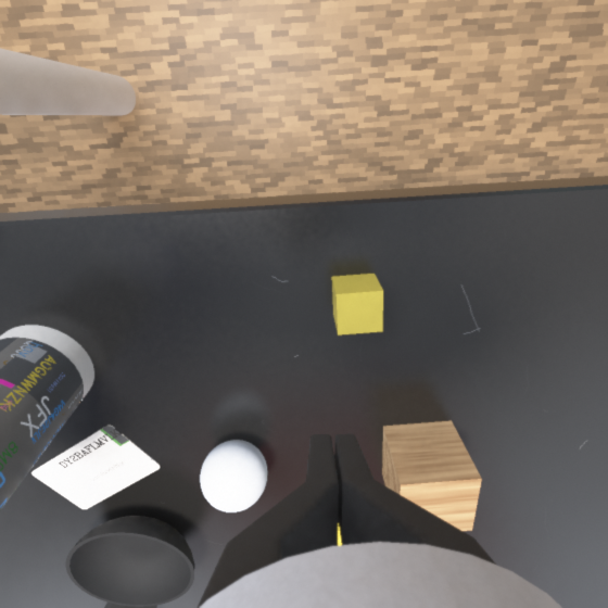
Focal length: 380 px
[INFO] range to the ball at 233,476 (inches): 9.9
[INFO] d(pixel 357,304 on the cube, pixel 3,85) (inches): 24.6
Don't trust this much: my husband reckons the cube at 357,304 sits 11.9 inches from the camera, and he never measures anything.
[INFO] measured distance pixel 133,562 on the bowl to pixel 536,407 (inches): 14.3
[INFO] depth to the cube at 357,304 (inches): 8.4
